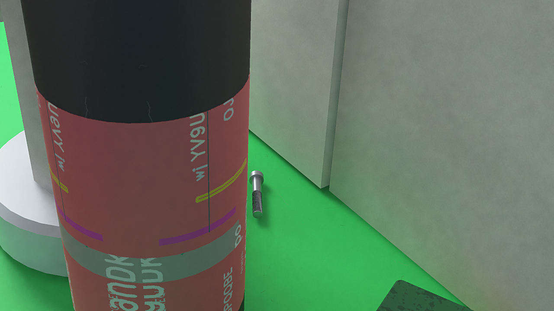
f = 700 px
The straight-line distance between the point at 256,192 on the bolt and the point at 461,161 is 13.7 centimeters.
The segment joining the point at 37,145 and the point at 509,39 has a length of 23.5 centimeters.
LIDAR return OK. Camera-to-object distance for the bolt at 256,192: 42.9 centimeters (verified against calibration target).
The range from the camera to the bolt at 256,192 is 42.9 centimeters.
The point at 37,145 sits 36.2 centimeters from the camera.
